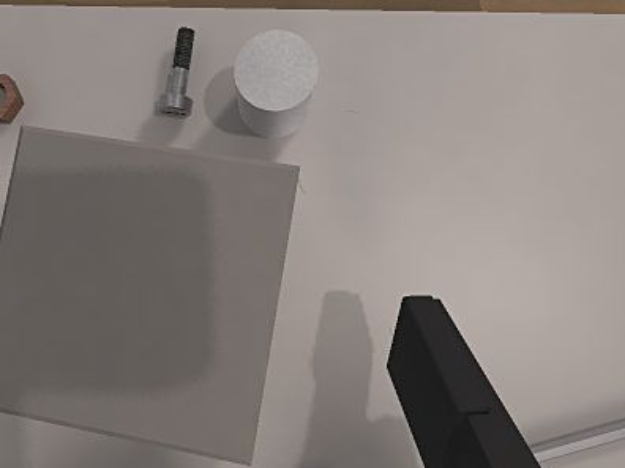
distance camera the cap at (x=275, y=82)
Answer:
14.9 cm
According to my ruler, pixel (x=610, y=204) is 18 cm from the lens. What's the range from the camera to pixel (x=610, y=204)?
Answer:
18 cm
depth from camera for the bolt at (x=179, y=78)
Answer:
16.7 cm
